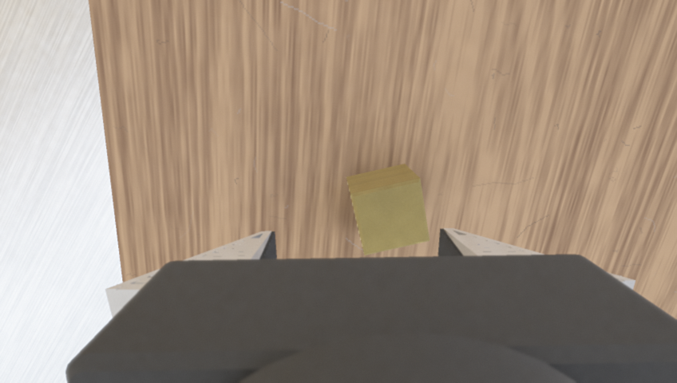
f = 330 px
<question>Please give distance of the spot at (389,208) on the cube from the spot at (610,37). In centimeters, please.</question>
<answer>12.1 cm</answer>
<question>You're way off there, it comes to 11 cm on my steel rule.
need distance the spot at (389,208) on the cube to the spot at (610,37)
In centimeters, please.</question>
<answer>11 cm</answer>
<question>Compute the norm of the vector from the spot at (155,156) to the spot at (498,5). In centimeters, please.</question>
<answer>14.5 cm</answer>
